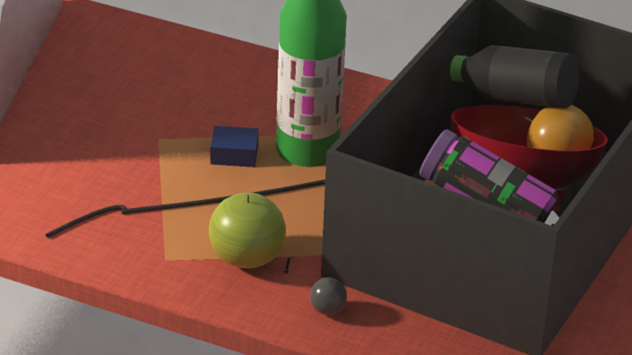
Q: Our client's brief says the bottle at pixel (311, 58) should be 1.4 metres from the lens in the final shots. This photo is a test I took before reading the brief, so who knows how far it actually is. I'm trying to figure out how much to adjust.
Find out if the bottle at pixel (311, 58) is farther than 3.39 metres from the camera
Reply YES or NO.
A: NO
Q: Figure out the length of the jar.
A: around 0.14 metres
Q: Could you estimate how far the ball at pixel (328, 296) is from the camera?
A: It's 2.19 metres away.
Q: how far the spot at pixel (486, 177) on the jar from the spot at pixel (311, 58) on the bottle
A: About 0.3 metres.
